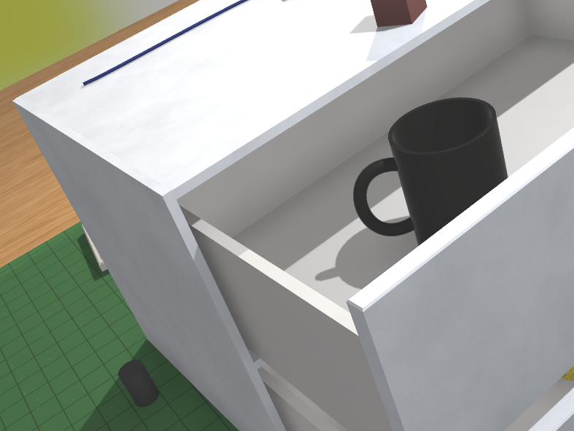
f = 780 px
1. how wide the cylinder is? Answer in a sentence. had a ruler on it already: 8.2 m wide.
It looks closer to 0.026 m, so I'd double-check that 8.2 m.
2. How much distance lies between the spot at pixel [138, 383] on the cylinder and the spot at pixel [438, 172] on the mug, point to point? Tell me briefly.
Roughly 0.401 m.
